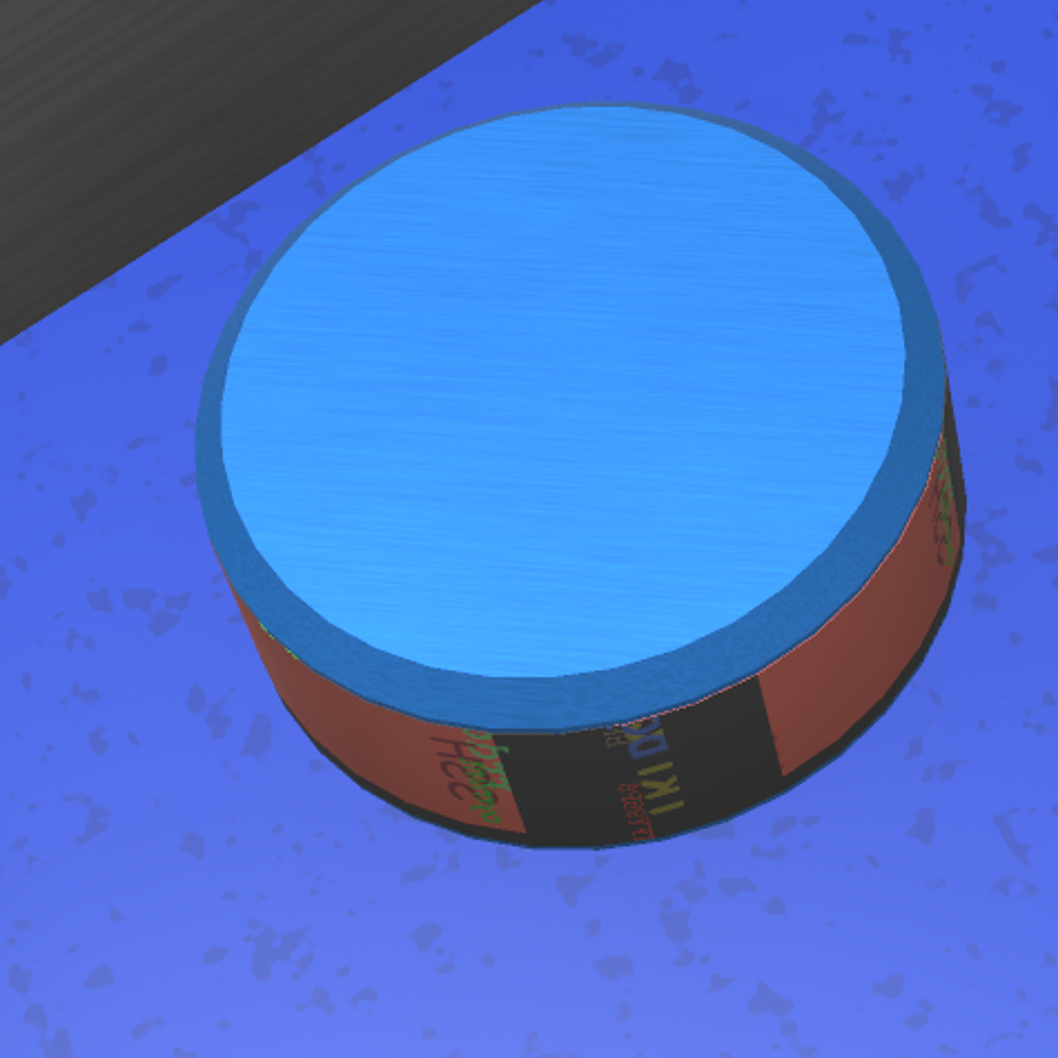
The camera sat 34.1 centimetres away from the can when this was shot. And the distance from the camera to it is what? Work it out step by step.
Depth = 34.1 cm, as given
There's nothing to calculate: the depth is 34.1 cm.
